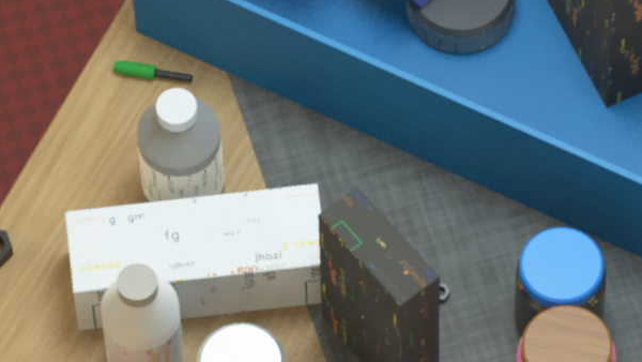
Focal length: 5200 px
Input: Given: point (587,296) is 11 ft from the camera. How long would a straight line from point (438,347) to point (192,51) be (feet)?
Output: 1 ft
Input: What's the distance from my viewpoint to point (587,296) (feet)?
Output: That's given as 11 ft.
